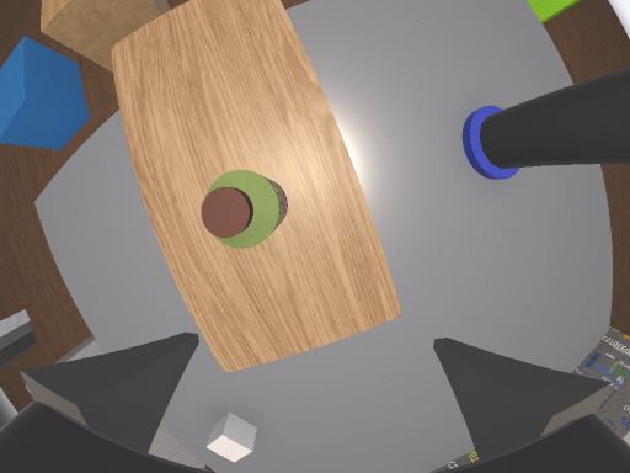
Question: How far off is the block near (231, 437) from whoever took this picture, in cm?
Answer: 27.2 centimeters

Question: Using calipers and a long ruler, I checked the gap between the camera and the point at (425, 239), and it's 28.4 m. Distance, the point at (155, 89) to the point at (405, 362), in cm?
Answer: 45.9 centimeters

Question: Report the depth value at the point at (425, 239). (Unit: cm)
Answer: 28.4 m can't be right. It looks like about 28.4 centimeters.

